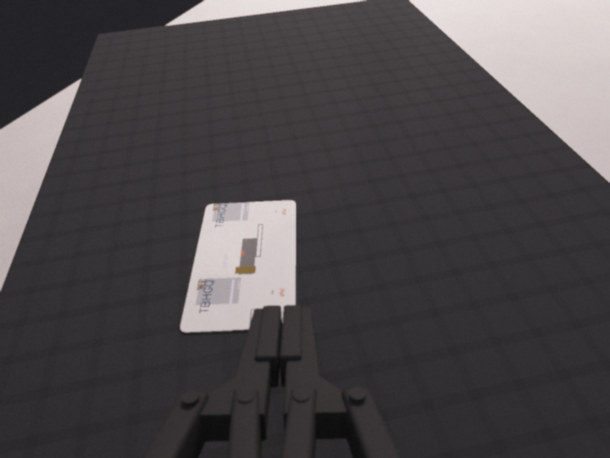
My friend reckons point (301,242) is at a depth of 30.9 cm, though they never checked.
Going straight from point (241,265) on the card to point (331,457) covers 10.1 cm.
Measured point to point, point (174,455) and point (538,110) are 32.2 cm apart.
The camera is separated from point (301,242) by 22.6 cm.
